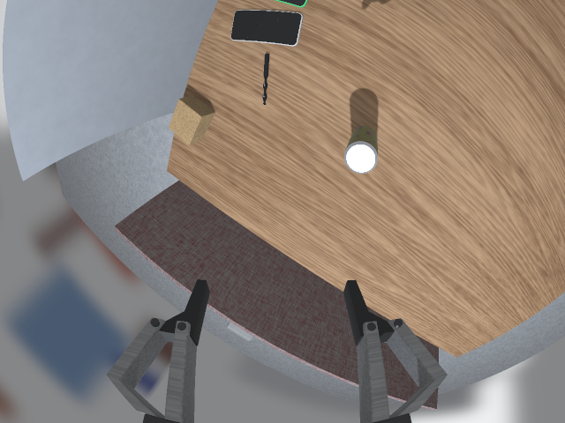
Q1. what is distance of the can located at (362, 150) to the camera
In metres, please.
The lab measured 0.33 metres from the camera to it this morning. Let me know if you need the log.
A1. 0.33 metres

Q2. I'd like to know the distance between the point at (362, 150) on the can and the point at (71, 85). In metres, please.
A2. roughly 0.769 metres

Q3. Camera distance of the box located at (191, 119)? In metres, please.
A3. roughly 0.497 metres

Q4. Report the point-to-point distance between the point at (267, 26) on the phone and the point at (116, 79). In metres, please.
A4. roughly 0.548 metres

